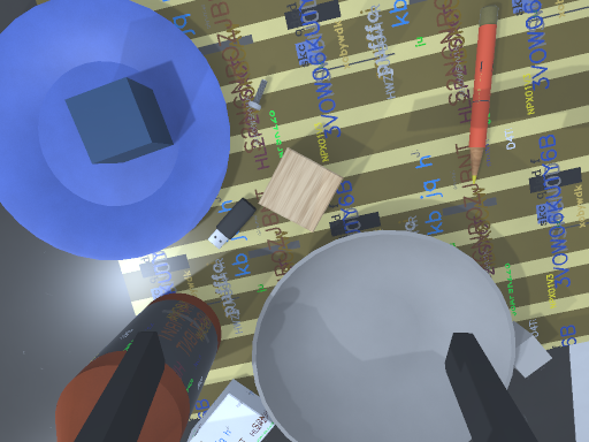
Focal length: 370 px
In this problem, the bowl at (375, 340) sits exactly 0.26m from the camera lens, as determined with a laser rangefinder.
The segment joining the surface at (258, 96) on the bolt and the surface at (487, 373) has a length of 0.2m.
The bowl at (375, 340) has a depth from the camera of 0.26m.
